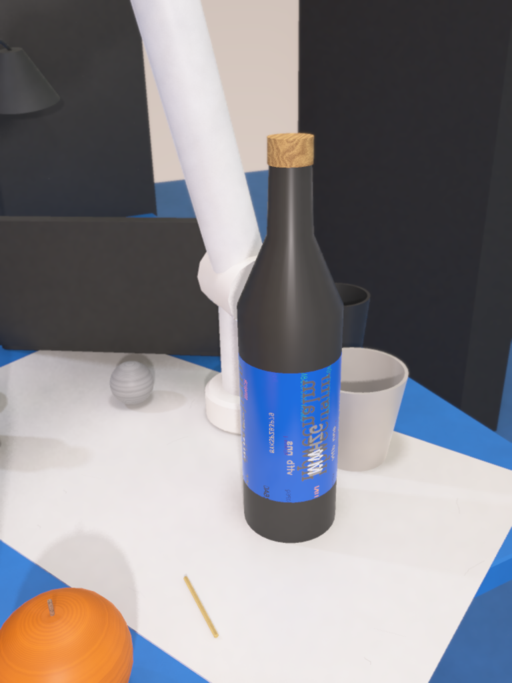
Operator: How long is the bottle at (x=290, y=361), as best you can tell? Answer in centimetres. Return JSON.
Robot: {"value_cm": 30.3}
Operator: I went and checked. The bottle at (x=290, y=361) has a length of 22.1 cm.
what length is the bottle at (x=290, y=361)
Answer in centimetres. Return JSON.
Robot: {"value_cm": 22.1}
